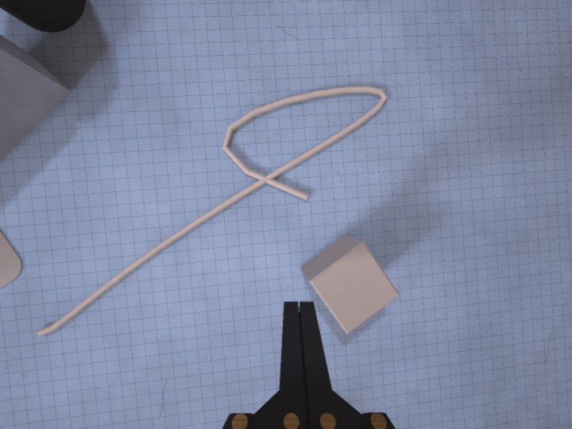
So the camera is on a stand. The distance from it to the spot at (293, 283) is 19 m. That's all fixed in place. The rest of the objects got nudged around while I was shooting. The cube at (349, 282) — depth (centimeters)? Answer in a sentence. The cube at (349, 282) sits about 15.5 centimeters away.
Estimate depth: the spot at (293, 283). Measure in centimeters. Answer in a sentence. About 19.2 centimeters, going by the photo. Is 19 m a typo?
